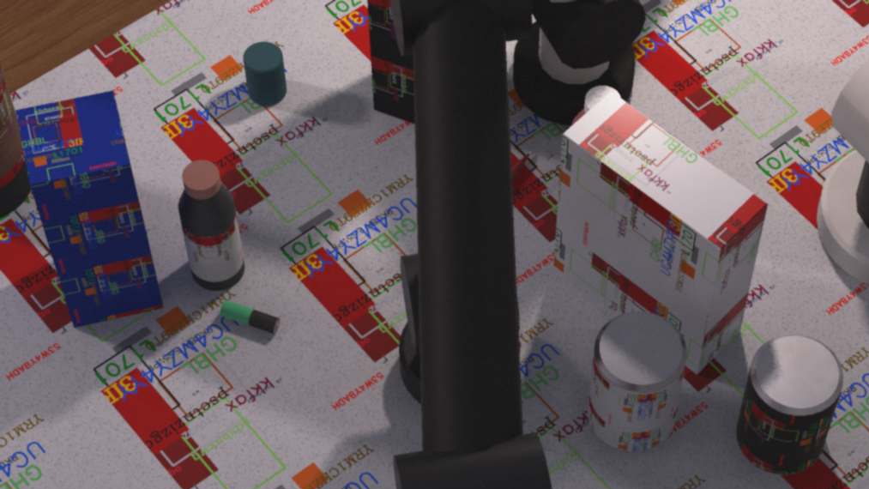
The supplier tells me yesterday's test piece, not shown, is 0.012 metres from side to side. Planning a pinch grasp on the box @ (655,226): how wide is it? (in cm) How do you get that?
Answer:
Depth ≈ 171.2 cm
Endpoints: (561, 159), (747, 300)
Apparent size = √((747 − 561)² + (300 − 159)²) = 233 px
Focal length ≈ 2090 px
Physical size = depth × apparent size / focal length = 171.2 × 233 / 2090 = 19.1 cm
